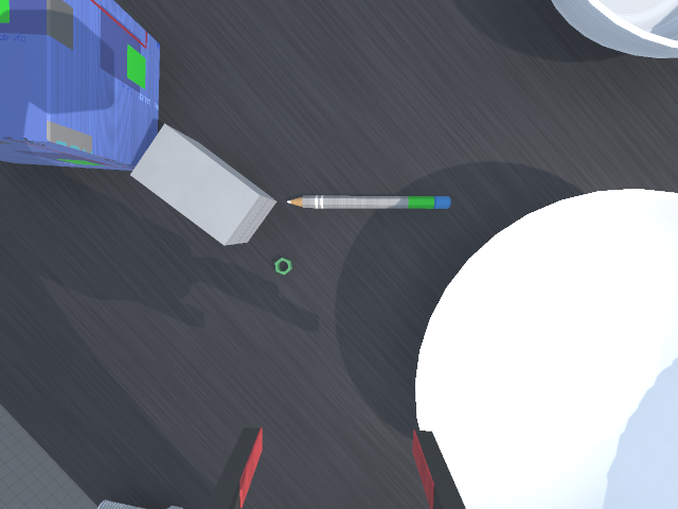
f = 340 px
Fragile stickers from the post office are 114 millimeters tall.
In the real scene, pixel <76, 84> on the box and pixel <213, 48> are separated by 88 millimeters, point to point.
